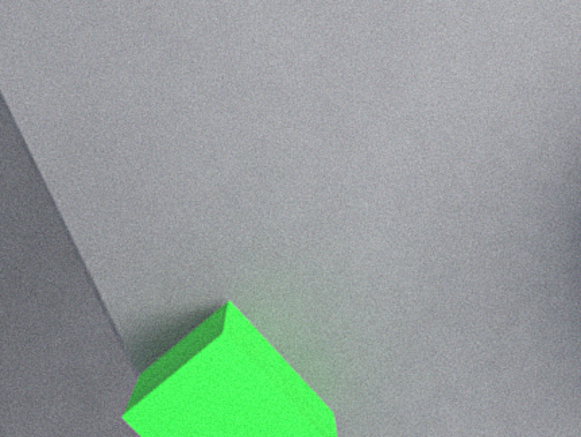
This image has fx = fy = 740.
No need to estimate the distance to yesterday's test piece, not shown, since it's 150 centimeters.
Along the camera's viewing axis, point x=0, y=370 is 100 centimeters out.
